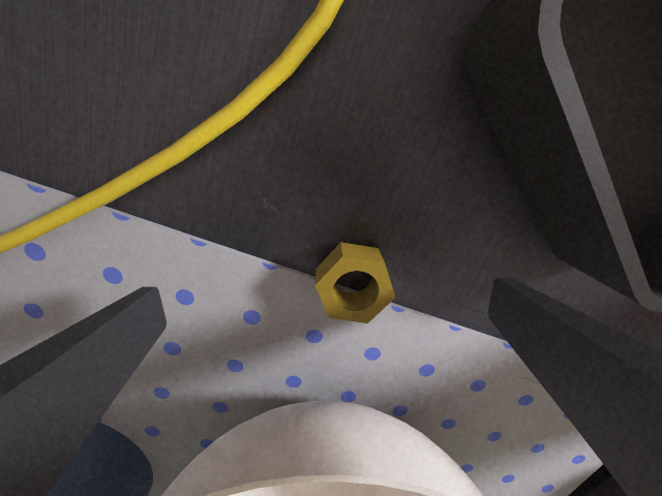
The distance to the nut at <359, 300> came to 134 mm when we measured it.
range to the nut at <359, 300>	134 mm
